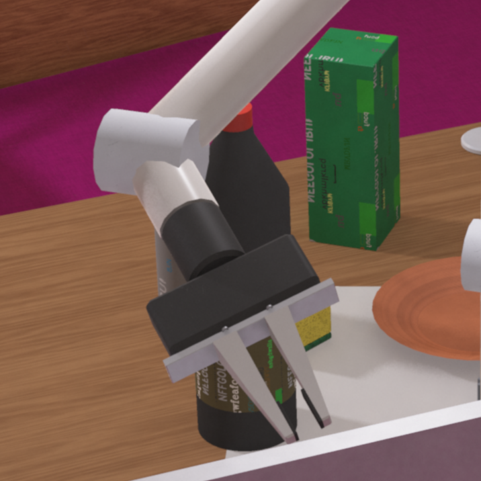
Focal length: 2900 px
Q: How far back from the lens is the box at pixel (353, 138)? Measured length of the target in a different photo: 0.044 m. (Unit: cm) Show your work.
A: Real size ≈ 21.3 cm
Opposite edges: (350, 30), (353, 247)
Size in the image = √((353 - 350)² + (247 - 30)²) = 217 px
Depth = focal length · real size / size in the image = 2900 · 21.3 / 217 = 284.7 cm
